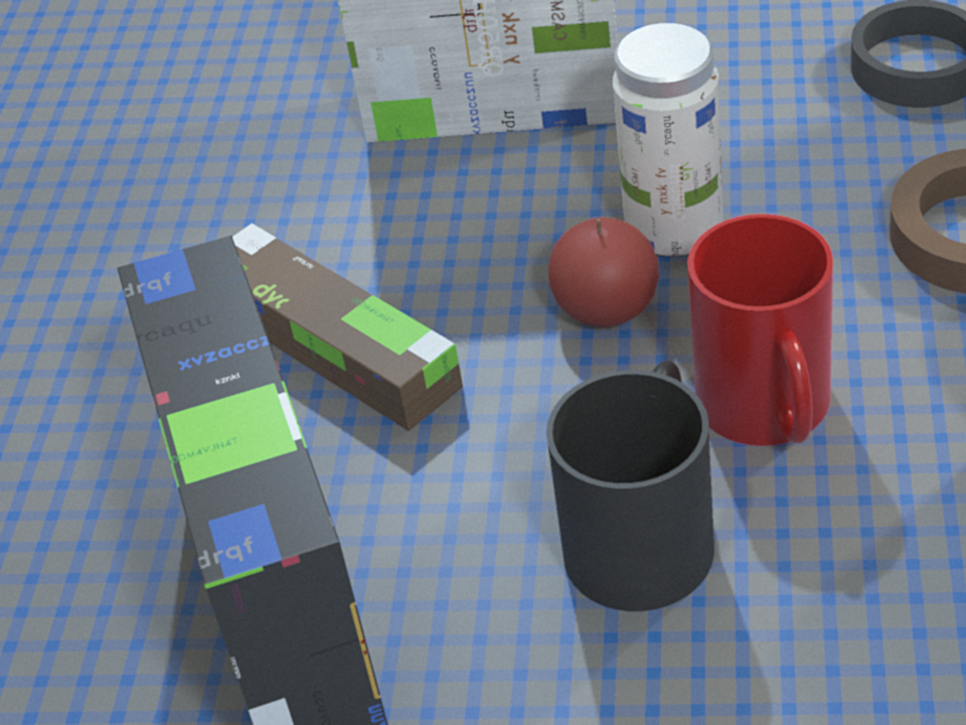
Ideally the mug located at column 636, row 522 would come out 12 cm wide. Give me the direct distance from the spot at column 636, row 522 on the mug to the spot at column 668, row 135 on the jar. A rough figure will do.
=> 27 cm
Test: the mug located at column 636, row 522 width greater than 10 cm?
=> no
